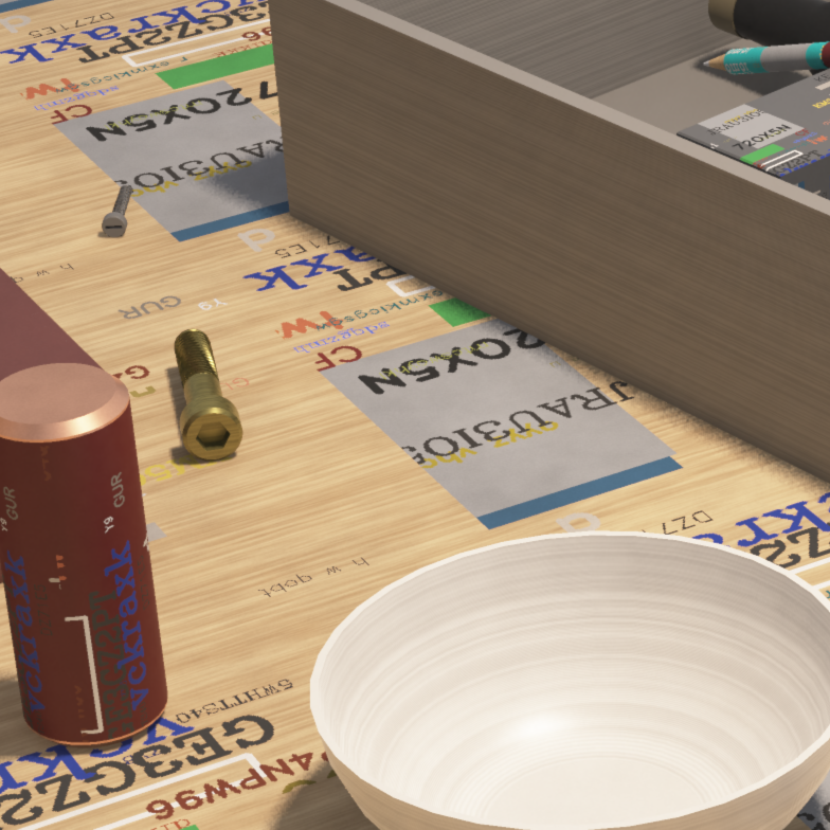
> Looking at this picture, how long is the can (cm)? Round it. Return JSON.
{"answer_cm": 14}
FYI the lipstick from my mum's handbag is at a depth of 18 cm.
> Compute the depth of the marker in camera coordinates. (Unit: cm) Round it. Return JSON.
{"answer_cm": 169}
